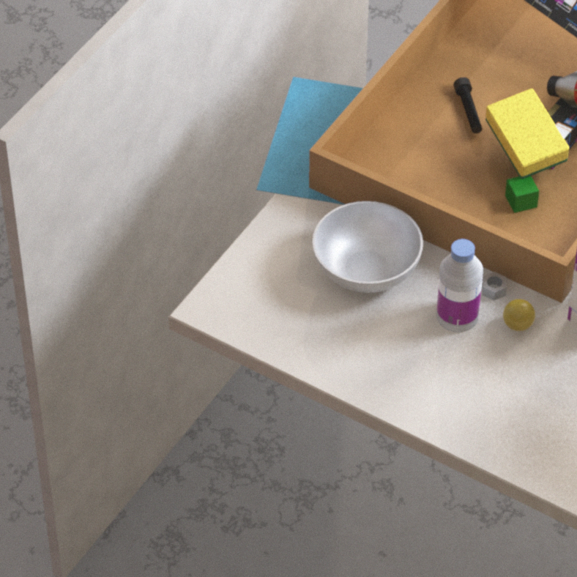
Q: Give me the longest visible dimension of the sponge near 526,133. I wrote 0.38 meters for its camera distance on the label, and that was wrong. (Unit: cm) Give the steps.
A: Depth ~ 328.0 cm
Endpoints: (506, 98), (548, 168)
Size in the image = sqrt((548 - 506)**2 + (168 - 98)**2) = 82 px
Focal length ~ 2360 px
Real size = depth * size in the image / focal length = 328.0 * 82 / 2360 = 11.4 cm
